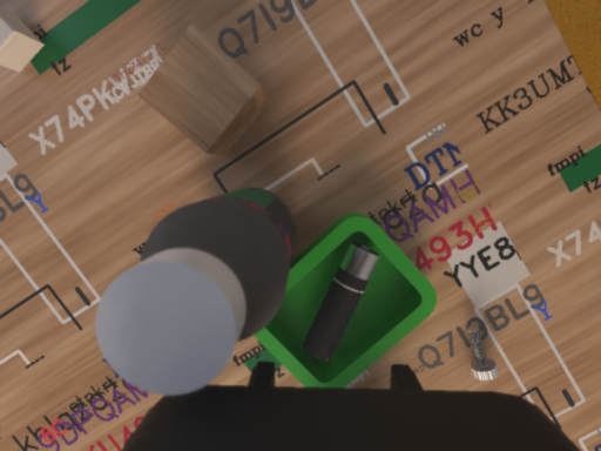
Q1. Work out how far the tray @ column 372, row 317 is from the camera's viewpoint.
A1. About 21.5 cm

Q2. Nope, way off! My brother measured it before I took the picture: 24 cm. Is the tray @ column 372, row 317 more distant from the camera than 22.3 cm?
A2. Yes

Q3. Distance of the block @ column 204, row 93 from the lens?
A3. About 18.1 cm

